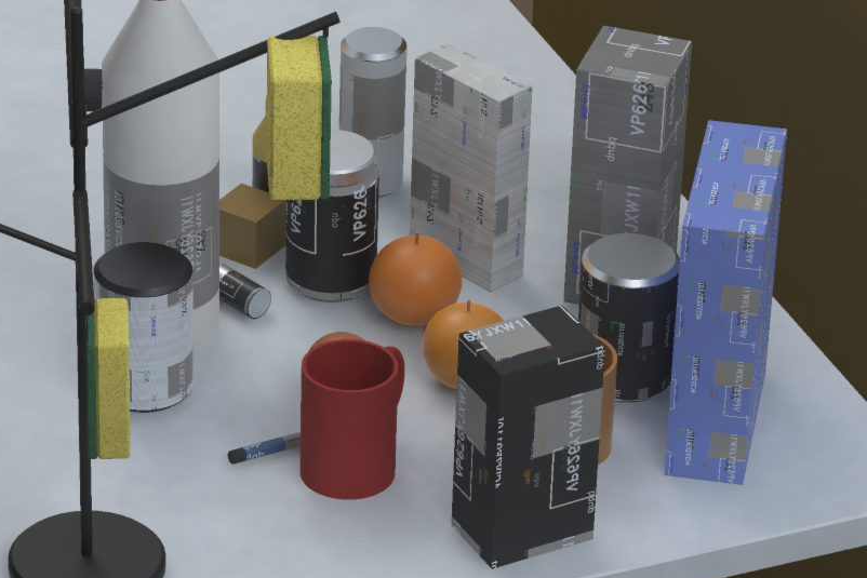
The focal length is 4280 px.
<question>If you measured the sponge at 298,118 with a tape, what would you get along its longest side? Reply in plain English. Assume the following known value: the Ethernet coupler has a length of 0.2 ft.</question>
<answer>Around 0.3 ft long.</answer>
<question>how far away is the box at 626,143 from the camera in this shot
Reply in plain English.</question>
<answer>Roughly 10.7 ft.</answer>
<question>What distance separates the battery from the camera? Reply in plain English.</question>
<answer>10.9 ft, roughly.</answer>
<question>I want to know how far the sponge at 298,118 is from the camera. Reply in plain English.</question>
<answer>The depth is 9.1 ft.</answer>
